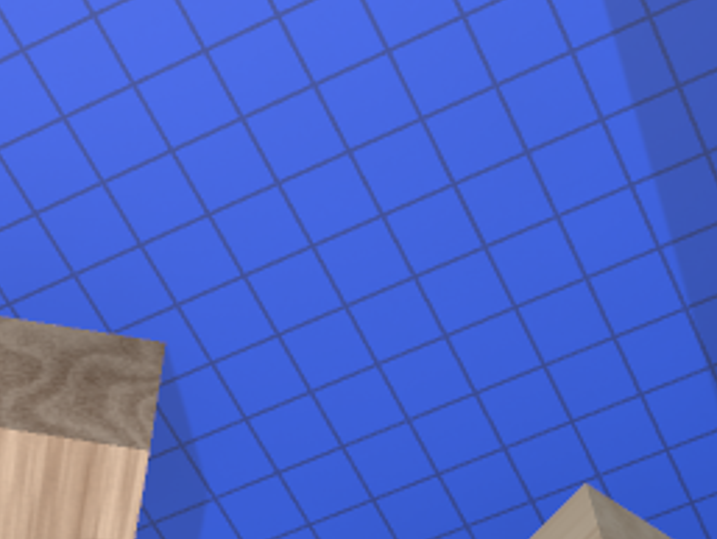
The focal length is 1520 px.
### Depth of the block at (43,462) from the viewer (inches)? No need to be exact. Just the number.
8

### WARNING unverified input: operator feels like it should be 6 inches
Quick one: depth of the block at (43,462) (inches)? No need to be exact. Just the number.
8

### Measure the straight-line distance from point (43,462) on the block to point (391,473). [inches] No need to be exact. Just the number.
2

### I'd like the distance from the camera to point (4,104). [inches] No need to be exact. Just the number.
8

